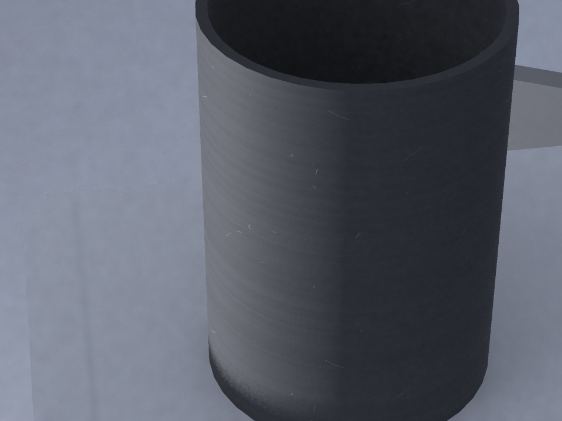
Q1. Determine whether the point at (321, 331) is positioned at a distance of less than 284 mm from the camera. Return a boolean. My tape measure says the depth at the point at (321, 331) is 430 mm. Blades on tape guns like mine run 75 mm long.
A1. False

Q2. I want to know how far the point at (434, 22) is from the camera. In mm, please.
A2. 455 mm

